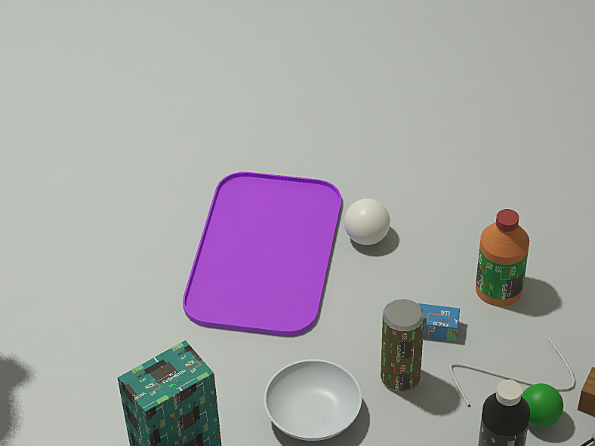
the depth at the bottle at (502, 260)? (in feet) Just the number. 6.3
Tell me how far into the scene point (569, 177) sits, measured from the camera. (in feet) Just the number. 7.1
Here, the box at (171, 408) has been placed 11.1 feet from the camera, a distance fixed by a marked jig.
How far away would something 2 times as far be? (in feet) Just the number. 22.2
